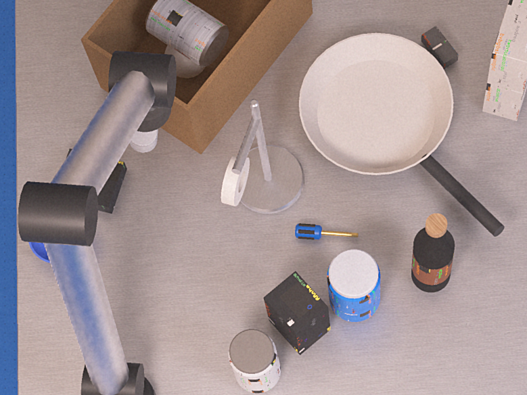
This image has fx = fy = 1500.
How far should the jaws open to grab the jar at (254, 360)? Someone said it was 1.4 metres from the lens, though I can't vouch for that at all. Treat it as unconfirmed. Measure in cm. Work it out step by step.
Depth ≈ 212.2 cm
Opposite edges: (233, 369), (276, 352)
Size in the image = √((276 − 233)² + (369 − 352)²) = 46 px
Real size = depth × size in the image ÷ focal length = 212.2 × 46 ÷ 1500 = 6.5 cm
